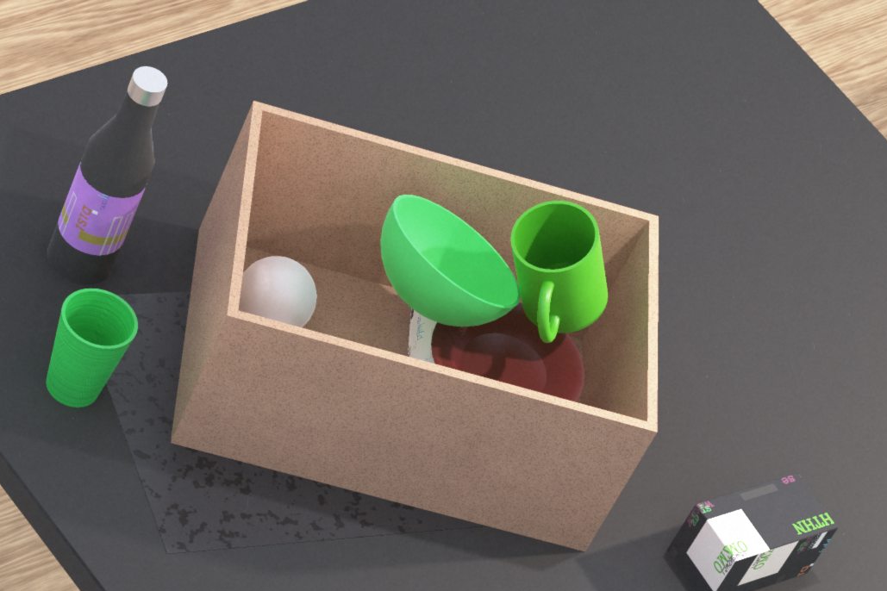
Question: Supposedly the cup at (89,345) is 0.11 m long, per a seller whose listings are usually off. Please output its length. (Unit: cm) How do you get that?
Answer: Distance from the camera ≈ 294.8 cm
Edge pixels: (51, 396), (114, 295)
Apparent size = √((114 - 51)² + (396 - 295)²) = 119 px
Focal length ≈ 3470 px
True size = distance from the camera · apparent size / focal length = 294.8 · 119 / 3470 = 10.1 cm
